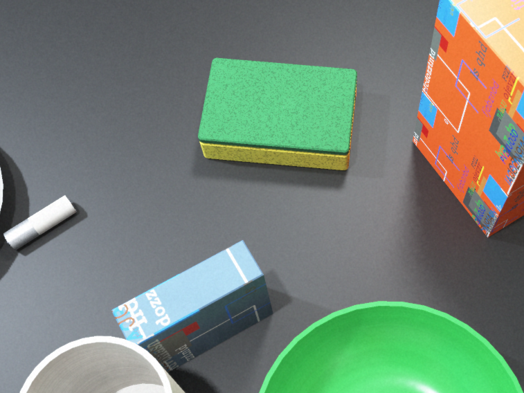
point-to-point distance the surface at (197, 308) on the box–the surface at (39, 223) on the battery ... 166 mm
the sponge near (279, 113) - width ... 75 mm
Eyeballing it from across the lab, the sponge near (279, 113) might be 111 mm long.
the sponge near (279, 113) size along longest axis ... 108 mm
